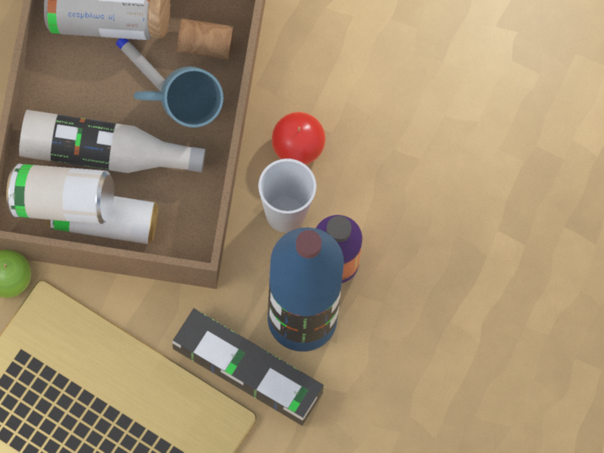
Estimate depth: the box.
Roughly 4.51 m.
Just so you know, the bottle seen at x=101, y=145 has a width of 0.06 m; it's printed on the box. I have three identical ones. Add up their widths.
0.18 m.
